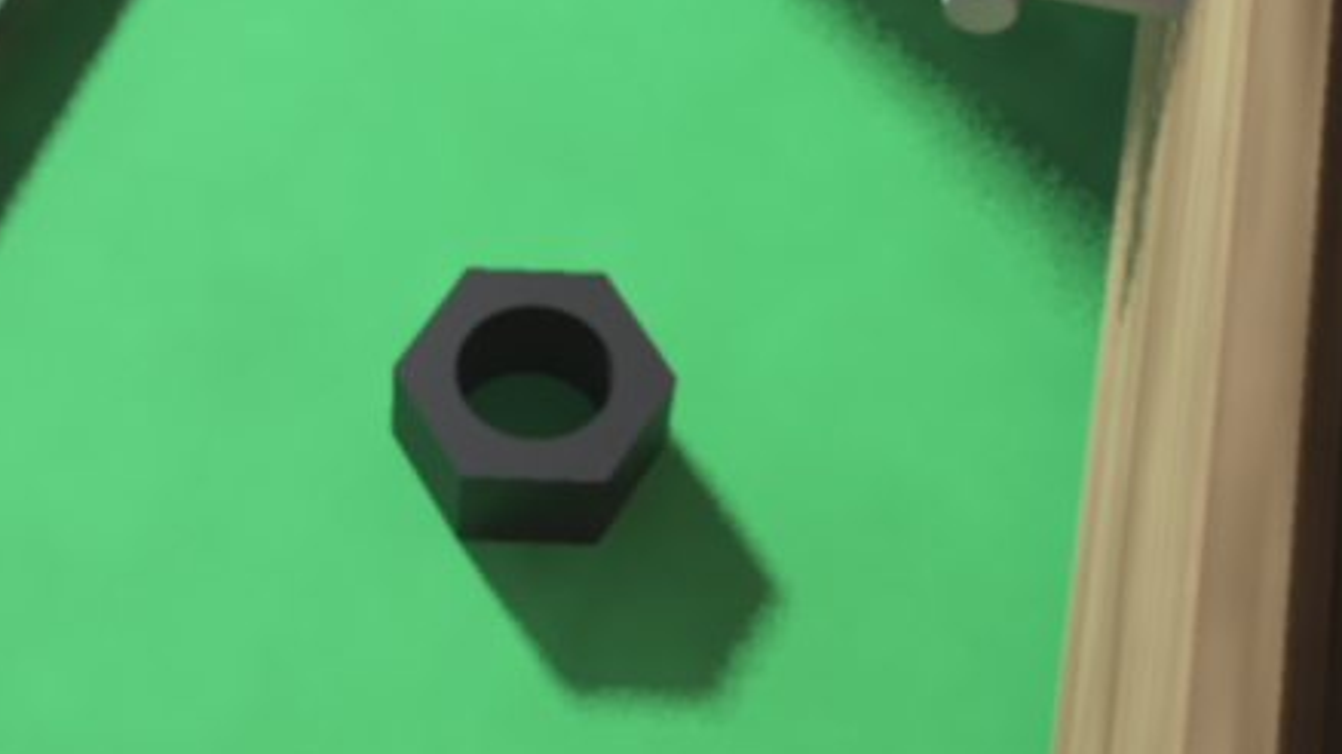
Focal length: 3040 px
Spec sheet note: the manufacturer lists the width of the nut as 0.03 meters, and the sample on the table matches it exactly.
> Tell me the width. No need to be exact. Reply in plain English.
Based on your figure, 0.03 meters.
